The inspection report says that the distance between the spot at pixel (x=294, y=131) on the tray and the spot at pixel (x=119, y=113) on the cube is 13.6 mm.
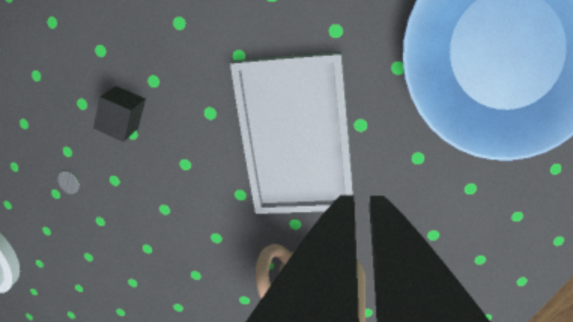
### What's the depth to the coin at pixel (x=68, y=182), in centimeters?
43.3 centimeters

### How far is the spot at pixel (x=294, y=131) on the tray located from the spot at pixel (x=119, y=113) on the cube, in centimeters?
About 13.6 centimeters, going by the photo. Is 13.6 mm a typo?

